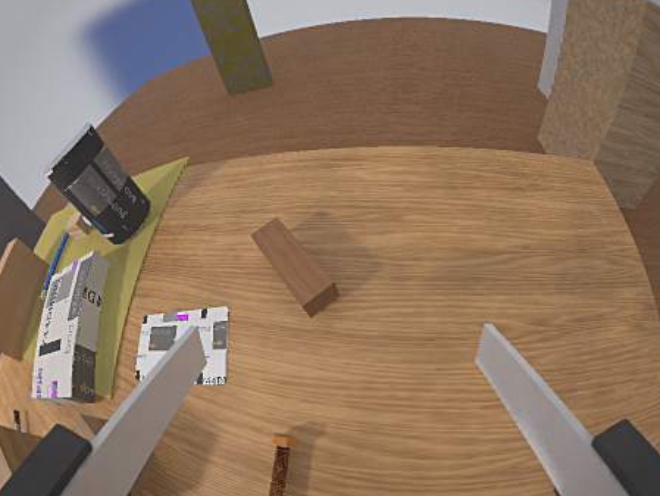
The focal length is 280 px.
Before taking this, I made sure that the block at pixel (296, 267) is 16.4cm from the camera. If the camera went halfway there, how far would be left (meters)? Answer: Going by the figure you gave, it's 0.082 meters.
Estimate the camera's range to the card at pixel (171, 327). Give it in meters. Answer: It's 0.178 meters away.
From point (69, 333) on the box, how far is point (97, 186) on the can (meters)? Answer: It comes to 0.134 meters.
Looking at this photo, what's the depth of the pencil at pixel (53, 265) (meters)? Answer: The camera is 0.257 meters from the pencil at pixel (53, 265).
